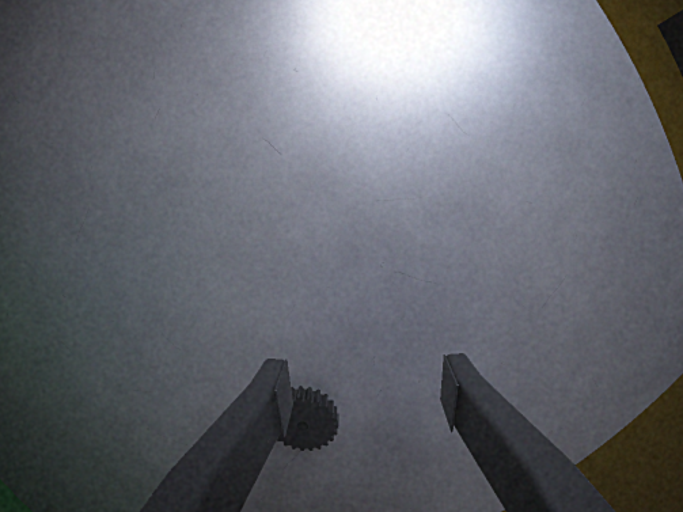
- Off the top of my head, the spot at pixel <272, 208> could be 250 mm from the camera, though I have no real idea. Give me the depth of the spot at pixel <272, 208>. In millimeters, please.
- 225 mm
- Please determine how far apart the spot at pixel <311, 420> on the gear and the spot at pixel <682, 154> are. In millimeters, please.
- 1390 mm
